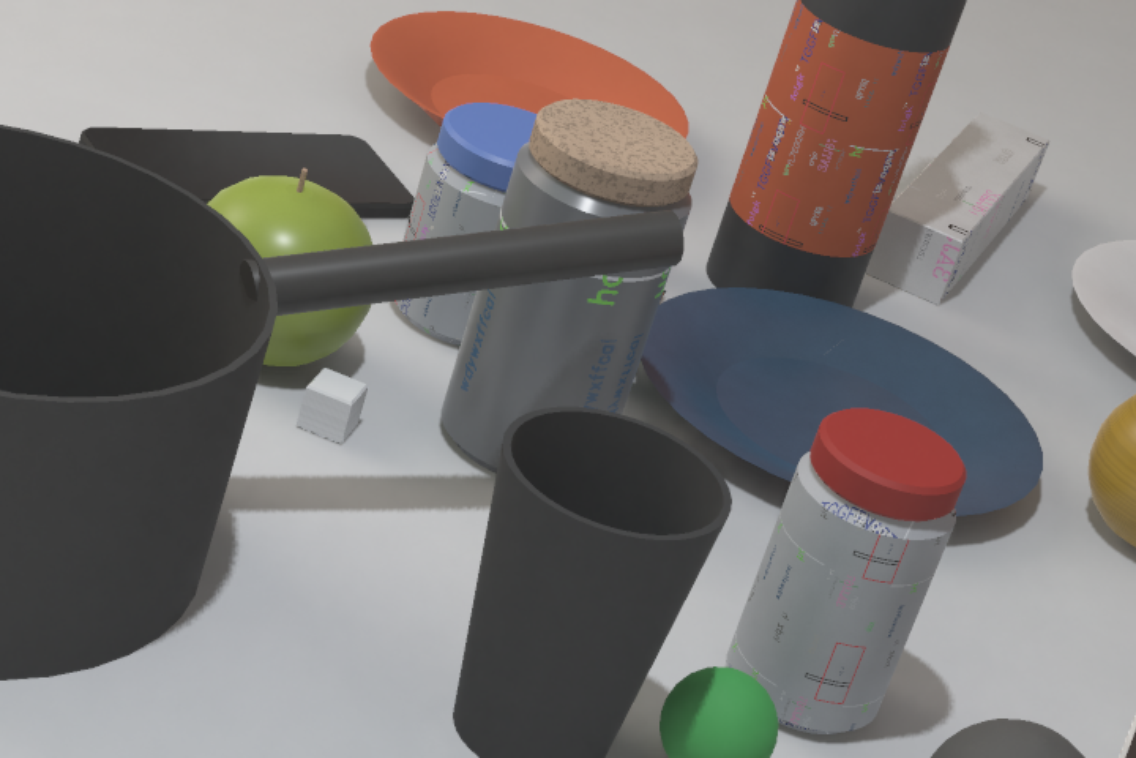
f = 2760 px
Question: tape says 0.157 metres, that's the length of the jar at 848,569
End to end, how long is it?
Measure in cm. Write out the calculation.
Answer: Actual size = 15.7 cm (given)
No estimate is needed, so the answer is 15.7 cm.
